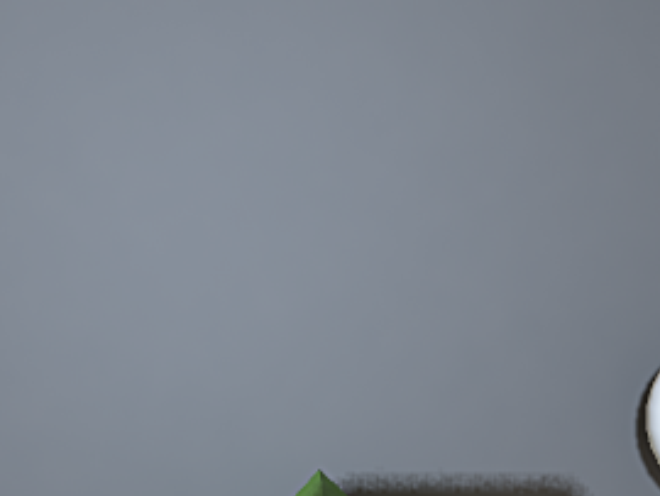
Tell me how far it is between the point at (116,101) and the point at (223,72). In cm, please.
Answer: 2.7
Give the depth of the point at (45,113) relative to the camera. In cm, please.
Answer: 20.6
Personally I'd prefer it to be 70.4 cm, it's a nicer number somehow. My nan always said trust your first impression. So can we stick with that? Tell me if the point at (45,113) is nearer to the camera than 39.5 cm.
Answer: yes
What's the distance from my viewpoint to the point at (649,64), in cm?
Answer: 21.2
